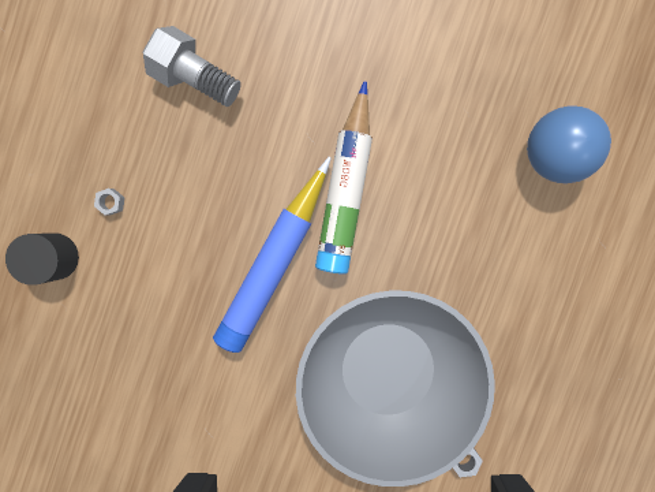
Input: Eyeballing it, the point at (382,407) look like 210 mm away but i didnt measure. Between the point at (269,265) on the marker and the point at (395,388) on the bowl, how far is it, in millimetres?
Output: 101 mm
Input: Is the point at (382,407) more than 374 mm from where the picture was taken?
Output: no
